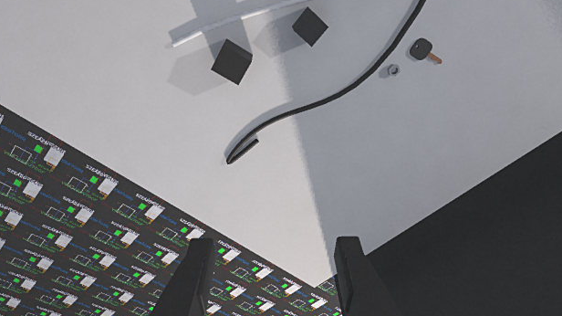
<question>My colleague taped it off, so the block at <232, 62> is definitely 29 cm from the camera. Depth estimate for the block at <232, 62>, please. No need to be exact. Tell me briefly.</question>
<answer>29 cm, going by the figure you gave.</answer>
